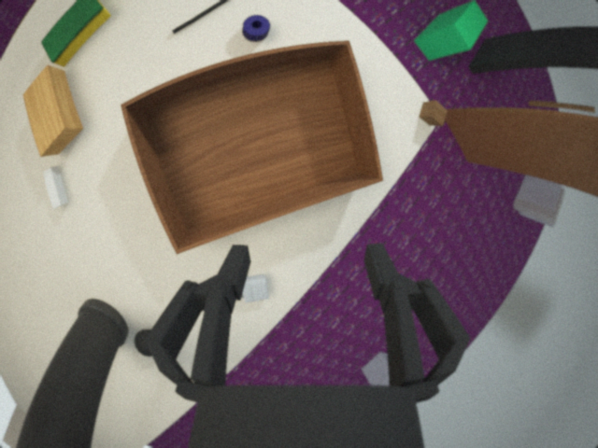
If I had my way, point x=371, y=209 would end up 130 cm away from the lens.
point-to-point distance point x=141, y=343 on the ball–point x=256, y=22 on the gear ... 42 cm.
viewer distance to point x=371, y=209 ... 30 cm.
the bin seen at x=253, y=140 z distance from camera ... 23.2 cm.
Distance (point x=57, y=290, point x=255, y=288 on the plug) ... 33.6 cm.
